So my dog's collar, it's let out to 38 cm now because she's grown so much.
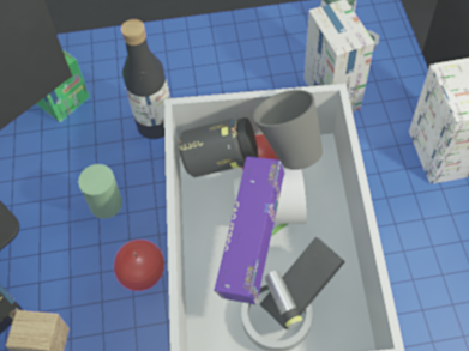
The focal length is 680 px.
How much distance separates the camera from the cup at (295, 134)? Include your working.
Physical size ≈ 7.1 cm
Endpoints: (268, 142), (316, 118)
Size in pixels = sqrt((316 - 268)^2 + (142 - 118)^2) = 54 px
Depth = focal length * physical size / size in pixels = 680 * 7.1 / 54 = 89.4 cm
